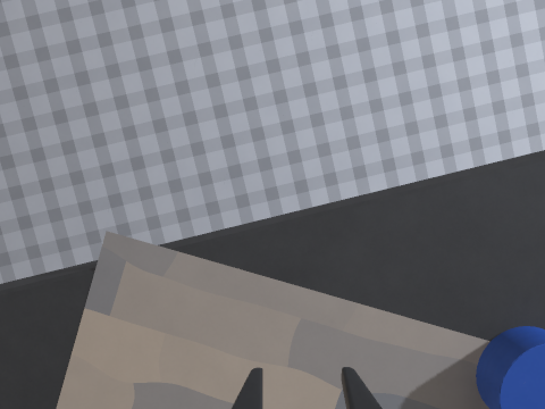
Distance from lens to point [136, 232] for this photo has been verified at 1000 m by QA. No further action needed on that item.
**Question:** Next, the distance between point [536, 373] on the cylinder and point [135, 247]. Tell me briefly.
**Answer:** ~213 millimeters

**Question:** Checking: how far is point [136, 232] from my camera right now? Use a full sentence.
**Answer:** About 1042 millimeters, going by the photo. Is 1000 m a typo?

